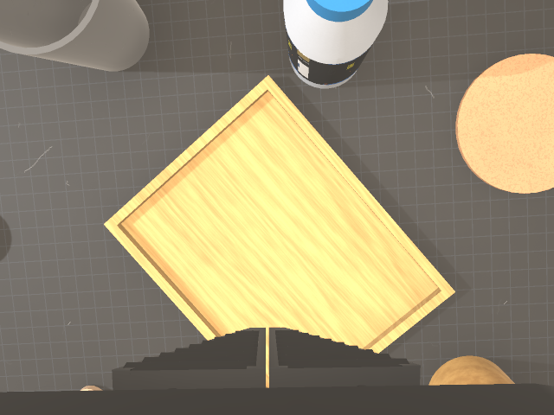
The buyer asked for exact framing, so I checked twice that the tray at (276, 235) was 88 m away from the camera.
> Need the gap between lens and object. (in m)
That 88 m doesn't fit this picture. I'd estimate 0.312 m.
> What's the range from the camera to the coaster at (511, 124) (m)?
0.296 m
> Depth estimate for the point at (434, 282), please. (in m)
0.302 m
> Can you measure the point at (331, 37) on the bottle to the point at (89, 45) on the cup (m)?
0.121 m
